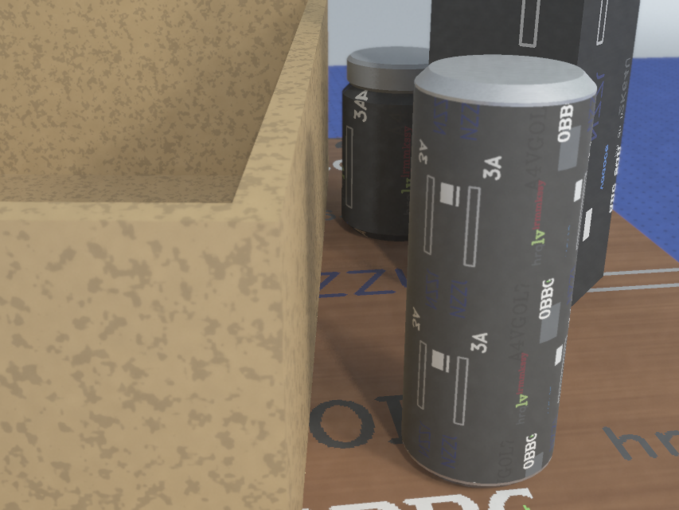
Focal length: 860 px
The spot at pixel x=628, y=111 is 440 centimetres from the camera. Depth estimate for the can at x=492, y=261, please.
28 centimetres
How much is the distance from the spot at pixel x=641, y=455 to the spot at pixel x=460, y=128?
16 centimetres
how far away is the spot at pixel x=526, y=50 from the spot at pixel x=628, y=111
429 centimetres
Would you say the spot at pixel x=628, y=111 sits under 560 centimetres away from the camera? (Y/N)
Y
